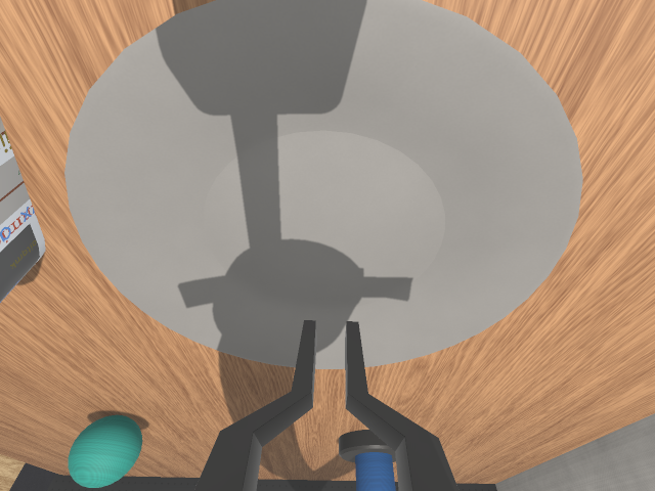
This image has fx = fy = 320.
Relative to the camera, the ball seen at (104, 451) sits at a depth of 32.1cm.
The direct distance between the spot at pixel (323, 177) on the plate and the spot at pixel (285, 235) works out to 3.9cm.
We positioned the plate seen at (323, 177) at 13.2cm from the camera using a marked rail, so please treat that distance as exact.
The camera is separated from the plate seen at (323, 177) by 13.2cm.
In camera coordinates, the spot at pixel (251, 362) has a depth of 26.6cm.
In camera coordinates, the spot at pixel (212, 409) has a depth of 35cm.
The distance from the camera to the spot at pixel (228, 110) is 10.6cm.
